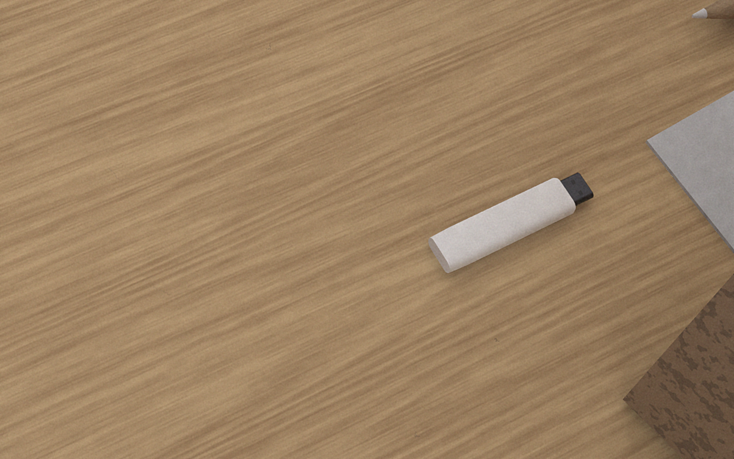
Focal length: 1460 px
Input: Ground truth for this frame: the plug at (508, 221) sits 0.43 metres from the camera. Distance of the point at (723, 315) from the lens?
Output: 0.35 metres.
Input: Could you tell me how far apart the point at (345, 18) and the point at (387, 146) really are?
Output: 0.047 metres.
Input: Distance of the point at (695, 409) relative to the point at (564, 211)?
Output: 0.076 metres.
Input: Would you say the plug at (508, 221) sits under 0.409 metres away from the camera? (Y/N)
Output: N.
